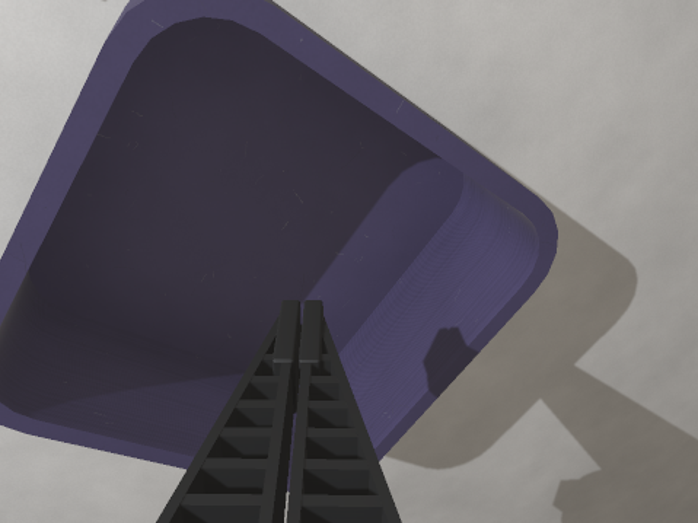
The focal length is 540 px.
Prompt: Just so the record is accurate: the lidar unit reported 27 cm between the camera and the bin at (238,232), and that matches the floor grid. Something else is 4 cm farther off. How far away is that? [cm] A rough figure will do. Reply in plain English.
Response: That would be 31 cm.

